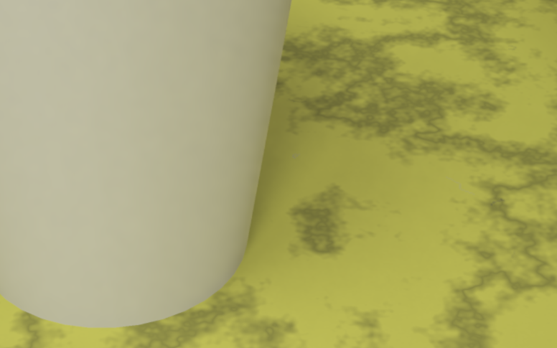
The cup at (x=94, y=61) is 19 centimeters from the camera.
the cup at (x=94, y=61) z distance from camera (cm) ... 19
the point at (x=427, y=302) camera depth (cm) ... 24
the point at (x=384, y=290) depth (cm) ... 24
